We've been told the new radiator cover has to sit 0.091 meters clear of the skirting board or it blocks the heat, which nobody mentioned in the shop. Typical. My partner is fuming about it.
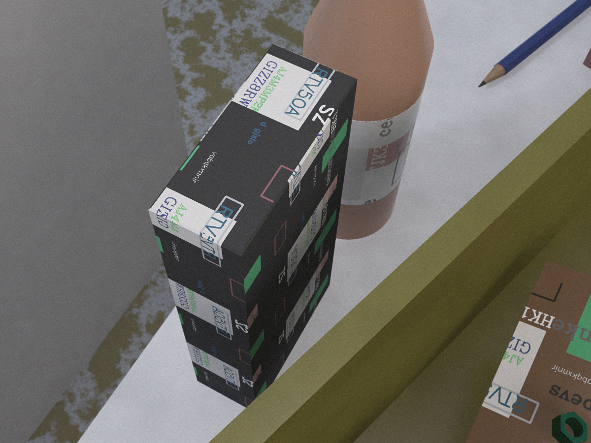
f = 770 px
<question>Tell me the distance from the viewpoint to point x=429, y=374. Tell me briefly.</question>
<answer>The camera depth at point x=429, y=374 is 0.413 meters.</answer>
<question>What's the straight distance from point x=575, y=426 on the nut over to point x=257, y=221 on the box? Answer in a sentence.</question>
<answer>Point x=575, y=426 on the nut and point x=257, y=221 on the box are 0.176 meters apart.</answer>
